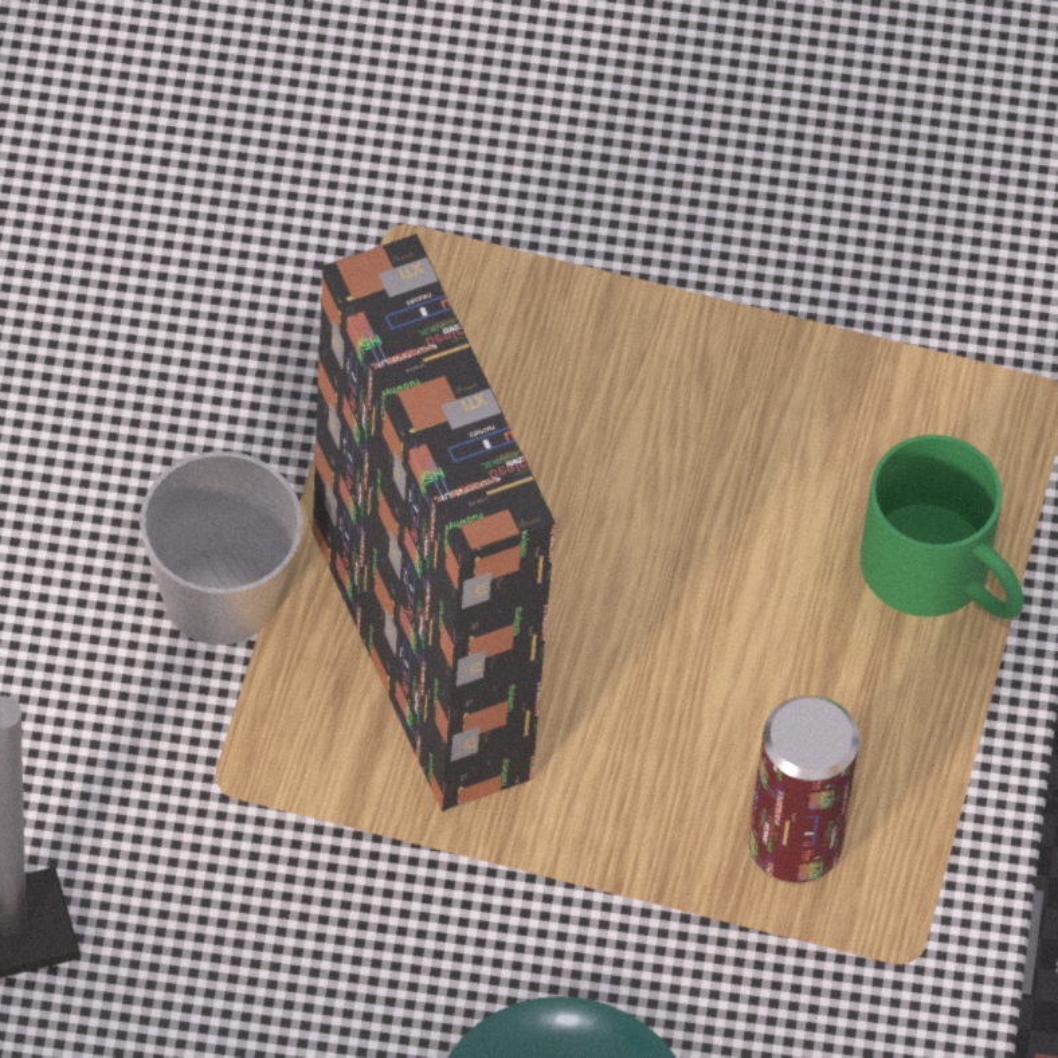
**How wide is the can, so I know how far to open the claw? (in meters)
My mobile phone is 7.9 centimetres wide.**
0.05 meters

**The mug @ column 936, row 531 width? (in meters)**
Around 0.07 meters across.

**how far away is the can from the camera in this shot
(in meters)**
Roughly 4.69 meters.

